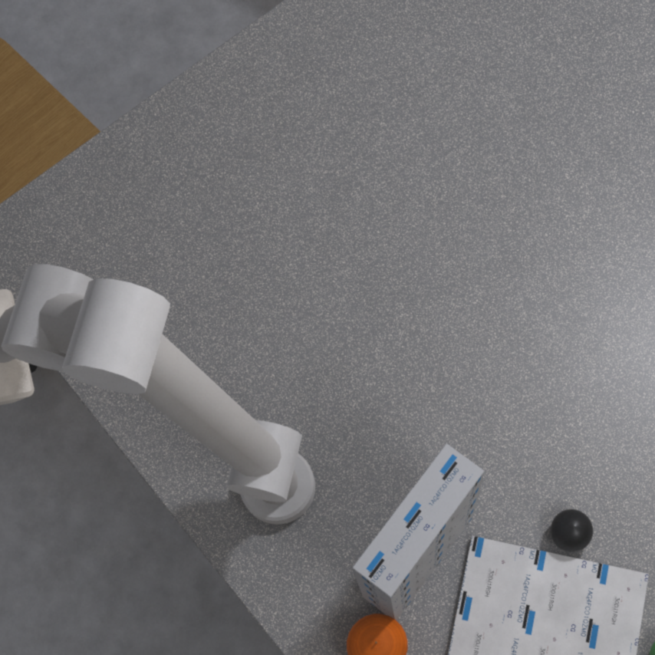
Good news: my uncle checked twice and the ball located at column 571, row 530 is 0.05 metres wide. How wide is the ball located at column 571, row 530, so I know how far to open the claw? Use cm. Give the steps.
Physical size = 5.0 cm (your figure)
Answer: 5.0 cm
